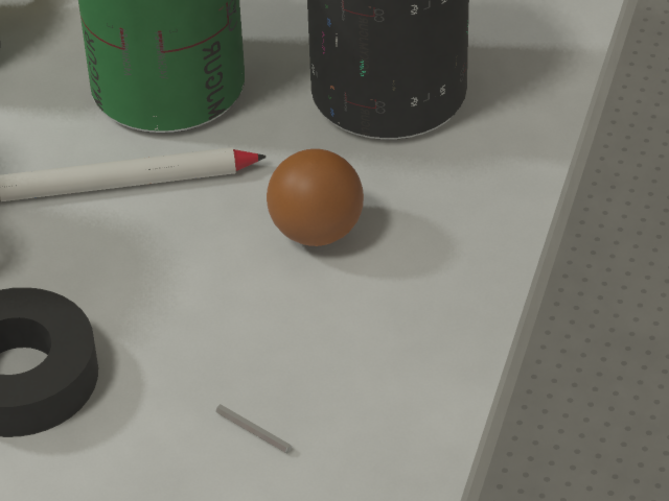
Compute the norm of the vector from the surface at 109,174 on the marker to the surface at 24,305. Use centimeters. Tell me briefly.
Straight line: 9.4 centimeters.
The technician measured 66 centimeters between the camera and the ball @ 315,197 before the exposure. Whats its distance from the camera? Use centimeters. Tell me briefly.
66 centimeters from the camera.
